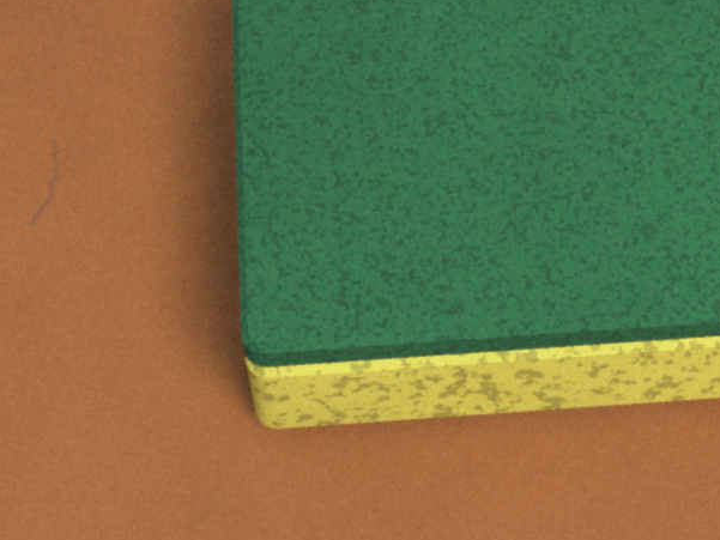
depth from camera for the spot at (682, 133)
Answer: The spot at (682, 133) sits about 29 centimeters away.
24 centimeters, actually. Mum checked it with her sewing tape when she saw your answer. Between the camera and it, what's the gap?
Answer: 24 centimeters from the camera.
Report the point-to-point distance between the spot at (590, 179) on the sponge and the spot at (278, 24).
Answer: It comes to 4.2 centimeters.
